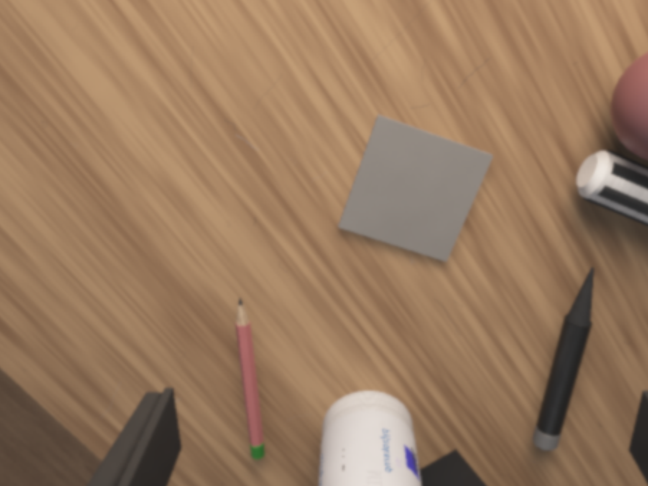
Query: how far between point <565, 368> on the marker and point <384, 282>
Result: 9.4 cm or so.
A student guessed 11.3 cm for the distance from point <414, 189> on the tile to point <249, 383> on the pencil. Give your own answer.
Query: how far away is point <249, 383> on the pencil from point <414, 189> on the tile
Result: About 12.2 cm apart.
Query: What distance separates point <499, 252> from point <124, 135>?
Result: Approximately 16.7 cm.
